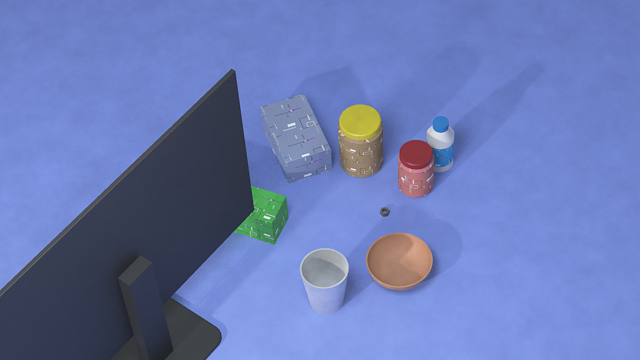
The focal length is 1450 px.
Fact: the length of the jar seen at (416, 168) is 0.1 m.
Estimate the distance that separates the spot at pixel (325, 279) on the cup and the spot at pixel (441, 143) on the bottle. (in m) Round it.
0.3 m.
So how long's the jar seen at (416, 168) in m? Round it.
0.1 m.
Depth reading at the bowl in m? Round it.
2.4 m.
